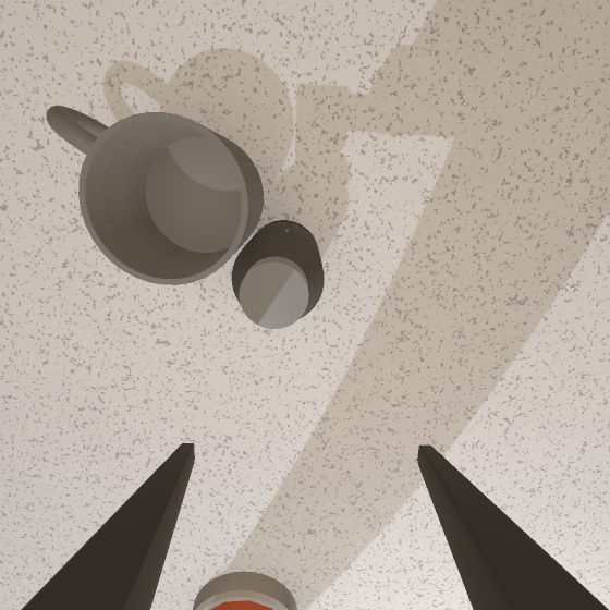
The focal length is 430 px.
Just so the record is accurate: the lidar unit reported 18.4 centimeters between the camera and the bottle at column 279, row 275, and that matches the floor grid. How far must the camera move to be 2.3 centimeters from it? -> 16.1 centimeters.
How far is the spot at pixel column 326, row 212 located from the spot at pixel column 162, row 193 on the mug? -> Roughly 10.4 centimeters.
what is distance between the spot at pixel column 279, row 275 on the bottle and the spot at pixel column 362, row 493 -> Roughly 23.2 centimeters.
